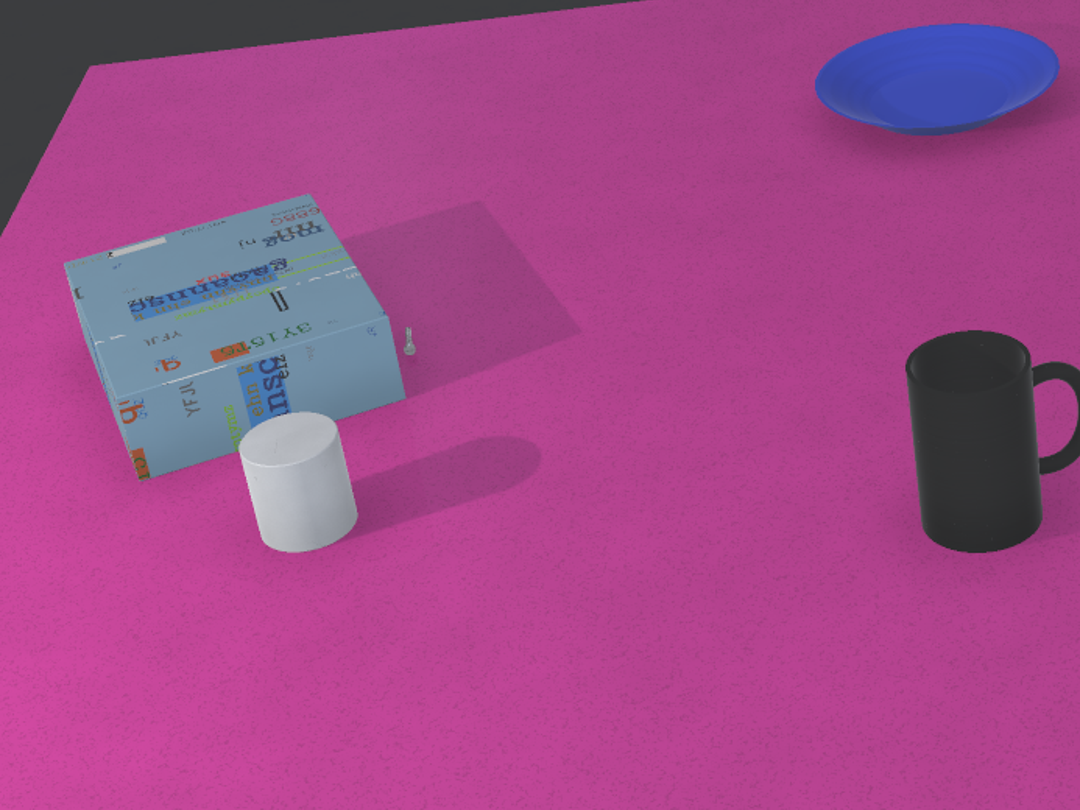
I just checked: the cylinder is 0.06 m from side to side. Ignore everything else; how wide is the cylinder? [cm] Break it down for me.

Physical span = 6.0 cm (your figure)
No estimate is needed, so the answer is 6.0 cm.
